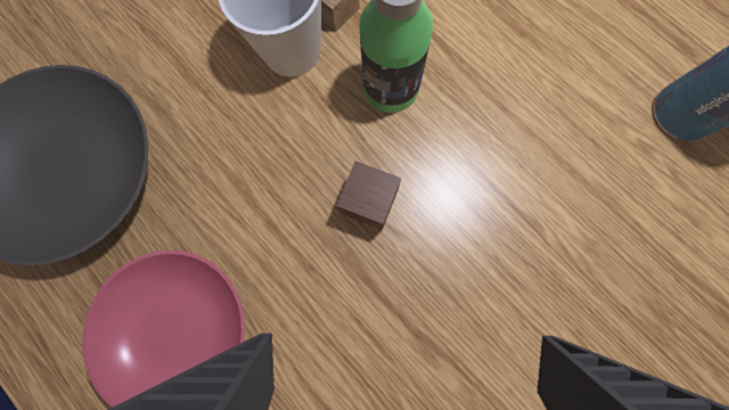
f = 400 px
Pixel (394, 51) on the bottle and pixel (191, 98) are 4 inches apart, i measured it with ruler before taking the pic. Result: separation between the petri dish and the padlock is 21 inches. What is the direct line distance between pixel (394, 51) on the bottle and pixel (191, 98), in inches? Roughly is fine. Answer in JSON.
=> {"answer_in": 4}
